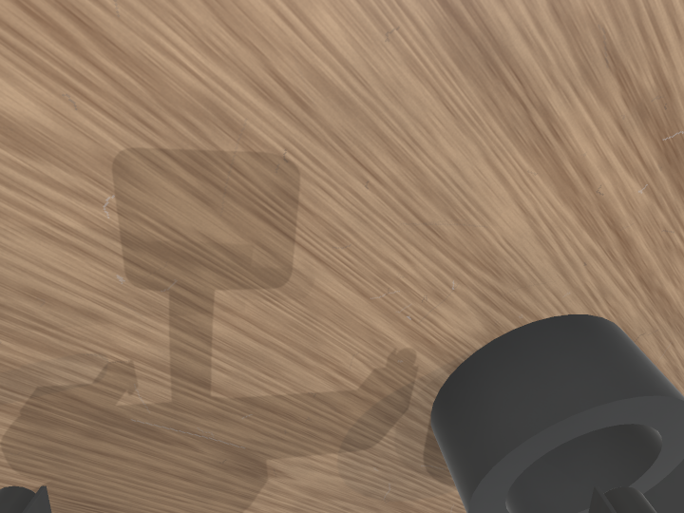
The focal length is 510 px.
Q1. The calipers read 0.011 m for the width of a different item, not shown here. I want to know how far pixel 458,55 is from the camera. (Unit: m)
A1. 0.152

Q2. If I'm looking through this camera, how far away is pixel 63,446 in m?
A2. 0.216

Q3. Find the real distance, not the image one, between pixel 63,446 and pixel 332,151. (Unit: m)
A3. 0.171

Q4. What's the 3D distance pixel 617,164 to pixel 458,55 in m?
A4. 0.082

